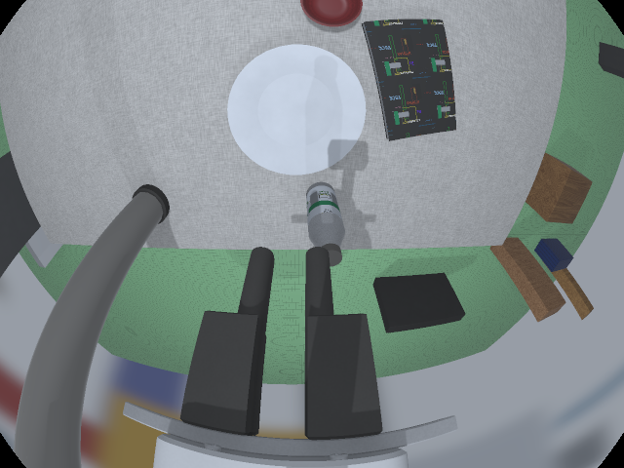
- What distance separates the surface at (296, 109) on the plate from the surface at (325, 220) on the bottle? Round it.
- 18 centimetres
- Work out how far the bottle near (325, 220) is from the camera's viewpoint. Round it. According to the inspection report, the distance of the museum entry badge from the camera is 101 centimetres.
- 31 centimetres
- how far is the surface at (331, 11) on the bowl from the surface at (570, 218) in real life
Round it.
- 248 centimetres
